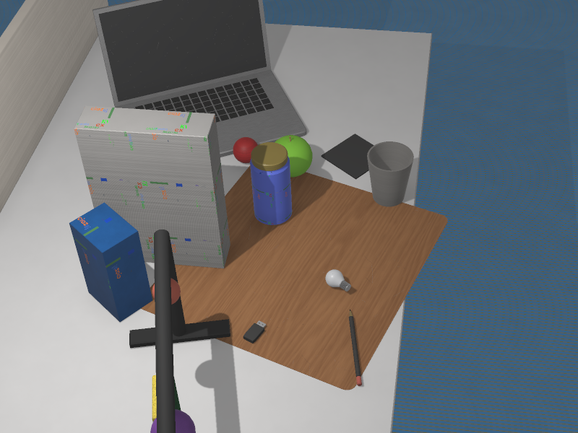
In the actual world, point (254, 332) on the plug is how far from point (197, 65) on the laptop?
0.68 metres.
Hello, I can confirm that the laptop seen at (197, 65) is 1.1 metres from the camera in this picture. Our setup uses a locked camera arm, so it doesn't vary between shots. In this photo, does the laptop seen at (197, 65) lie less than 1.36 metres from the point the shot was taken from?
Yes.
